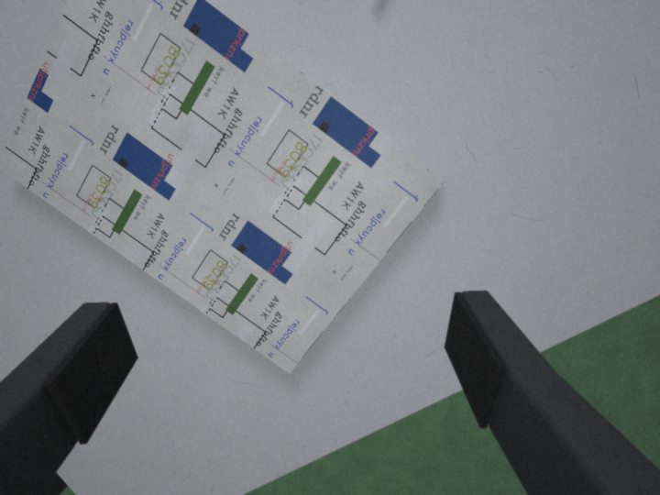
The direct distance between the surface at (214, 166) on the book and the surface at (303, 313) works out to 86mm.
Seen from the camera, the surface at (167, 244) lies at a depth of 179mm.
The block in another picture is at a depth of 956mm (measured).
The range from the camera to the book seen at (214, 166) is 168mm.
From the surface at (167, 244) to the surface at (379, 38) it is 143mm.
